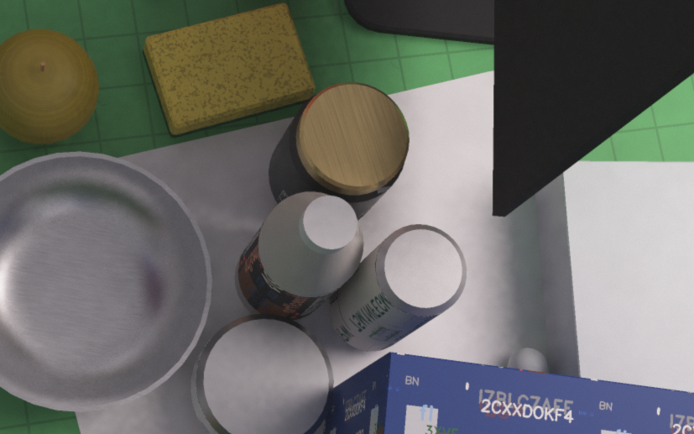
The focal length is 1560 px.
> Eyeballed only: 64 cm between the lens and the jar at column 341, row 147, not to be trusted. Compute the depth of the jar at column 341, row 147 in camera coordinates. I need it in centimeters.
92 cm.
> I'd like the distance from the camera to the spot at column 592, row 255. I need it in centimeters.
98.8 cm.
